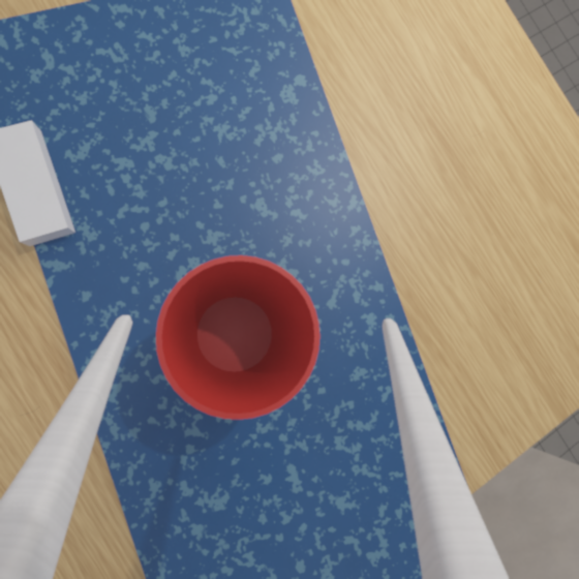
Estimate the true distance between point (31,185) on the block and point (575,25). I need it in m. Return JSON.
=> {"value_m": 1.42}
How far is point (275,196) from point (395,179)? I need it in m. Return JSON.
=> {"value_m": 0.102}
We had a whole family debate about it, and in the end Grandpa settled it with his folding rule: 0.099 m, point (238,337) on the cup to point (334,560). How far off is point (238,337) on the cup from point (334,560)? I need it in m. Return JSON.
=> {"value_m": 0.099}
